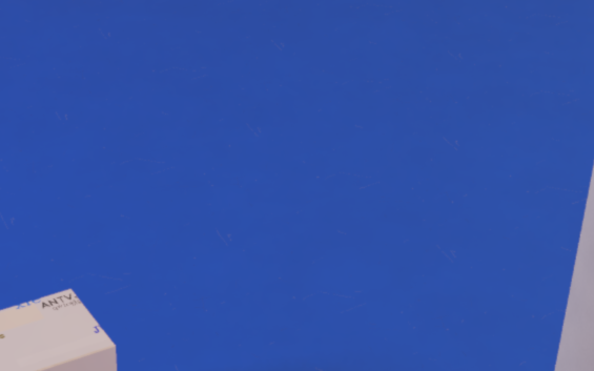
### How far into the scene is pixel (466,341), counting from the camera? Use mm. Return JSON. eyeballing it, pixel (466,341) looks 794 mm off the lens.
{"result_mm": 1008}

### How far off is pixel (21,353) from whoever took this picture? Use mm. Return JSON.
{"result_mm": 862}

